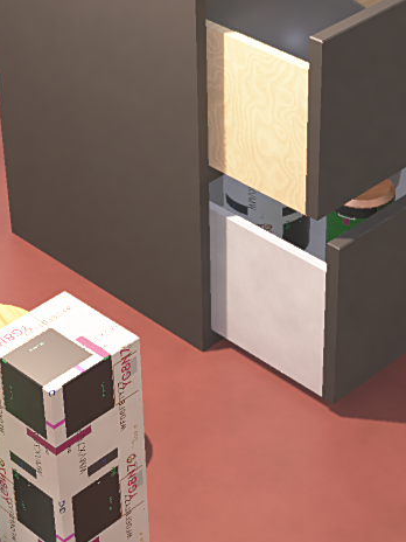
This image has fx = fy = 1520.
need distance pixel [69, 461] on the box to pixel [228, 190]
Somewhere around 44.2 cm.

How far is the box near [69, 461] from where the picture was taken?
92.3 cm or so.

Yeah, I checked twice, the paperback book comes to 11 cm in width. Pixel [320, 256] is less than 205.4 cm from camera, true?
Yes.

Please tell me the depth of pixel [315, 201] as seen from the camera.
I'd say 109.9 cm.

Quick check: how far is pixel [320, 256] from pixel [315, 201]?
I'd say 25 cm.

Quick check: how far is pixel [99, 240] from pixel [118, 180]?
Around 7.9 cm.

